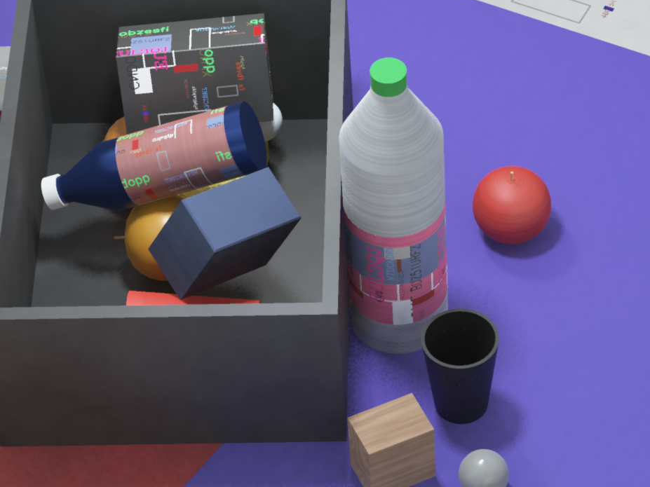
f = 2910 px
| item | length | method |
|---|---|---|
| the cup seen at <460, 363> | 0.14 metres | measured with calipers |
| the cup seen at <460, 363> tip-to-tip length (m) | 0.14 |
